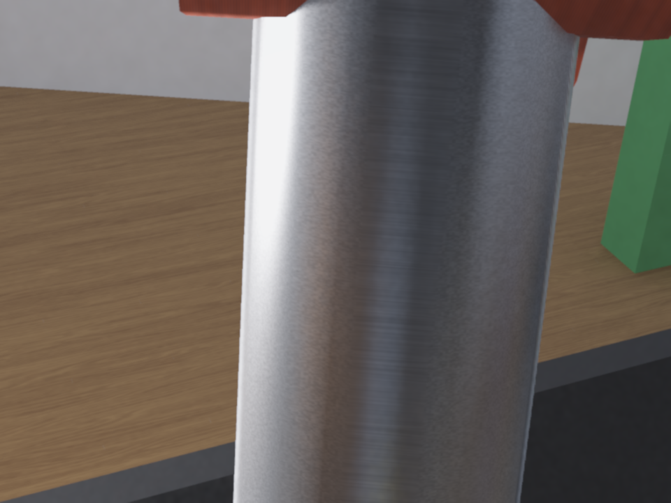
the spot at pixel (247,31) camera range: 2979mm
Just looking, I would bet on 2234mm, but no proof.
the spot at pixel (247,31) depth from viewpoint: 2979mm
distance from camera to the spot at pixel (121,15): 2959mm
